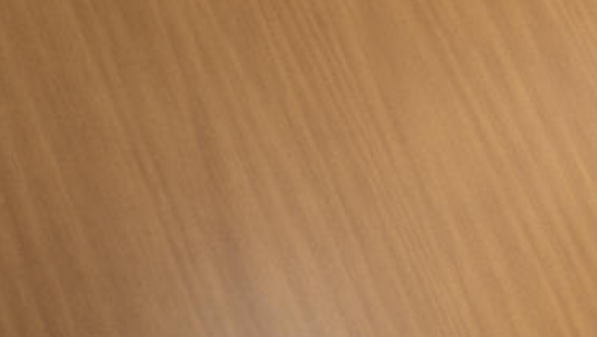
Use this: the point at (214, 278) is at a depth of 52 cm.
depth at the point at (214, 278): 52 cm.
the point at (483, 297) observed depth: 55.1 cm.
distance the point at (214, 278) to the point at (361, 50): 22 cm.
